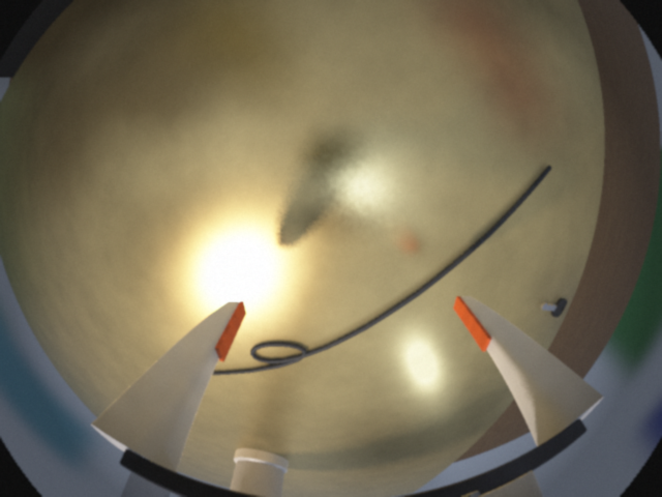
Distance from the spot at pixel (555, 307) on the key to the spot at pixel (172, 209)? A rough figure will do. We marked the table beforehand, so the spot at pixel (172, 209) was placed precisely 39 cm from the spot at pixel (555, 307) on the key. 39 cm
